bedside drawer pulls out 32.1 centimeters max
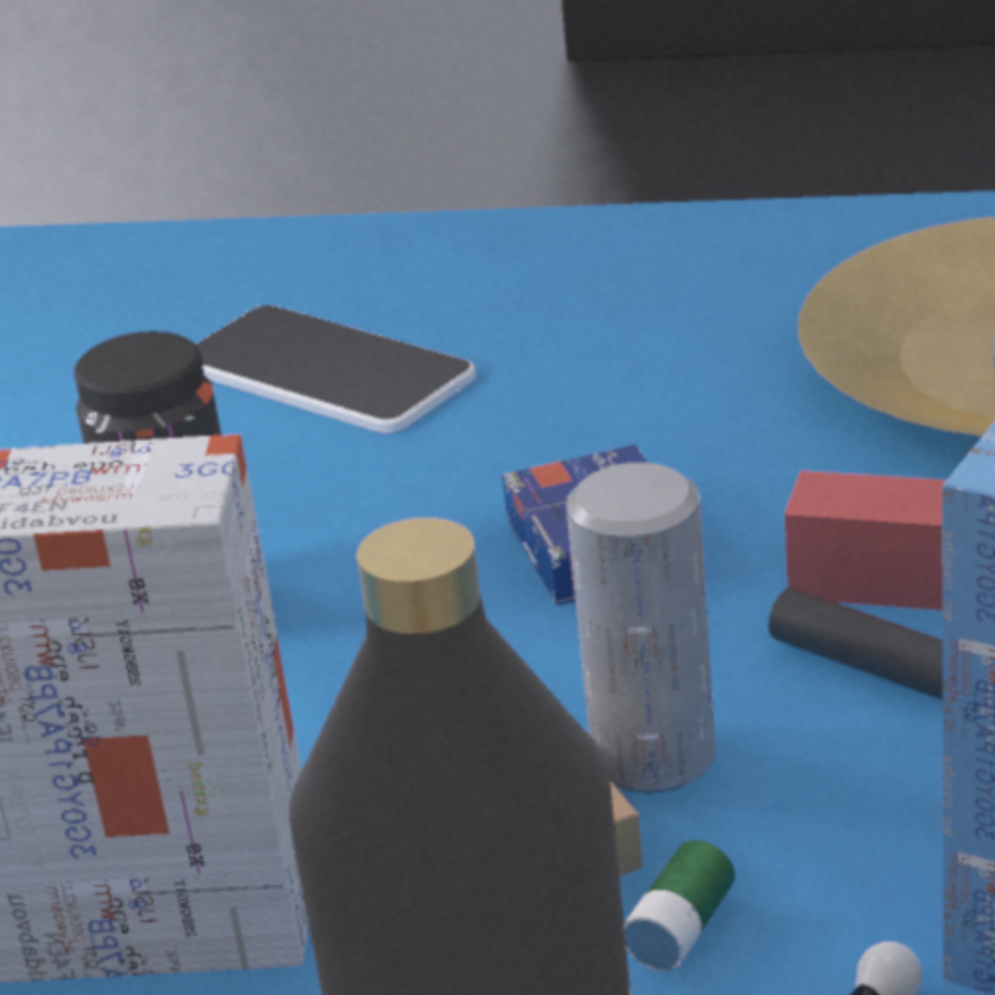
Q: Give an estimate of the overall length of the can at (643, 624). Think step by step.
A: Depth ≈ 103.6 cm
Opposite edges: (629, 465), (657, 790)
Size in the image = √((657 − 629)² + (790 − 465)²) = 326 px
Focal length ≈ 2540 px
True size = depth × size in the image ÷ focal length = 103.6 × 326 ÷ 2540 = 13.3 cm
